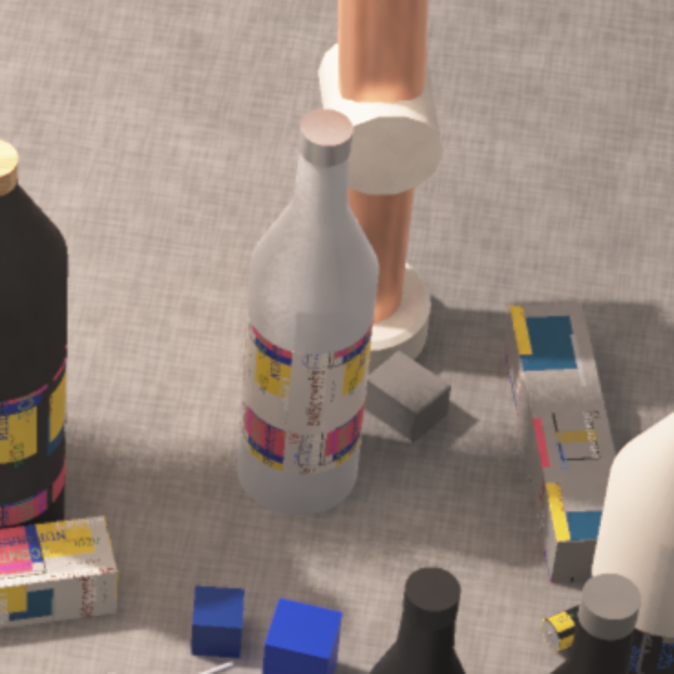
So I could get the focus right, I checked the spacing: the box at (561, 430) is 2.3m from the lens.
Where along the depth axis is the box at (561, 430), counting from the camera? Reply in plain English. The box at (561, 430) is at a depth of 2.3m.
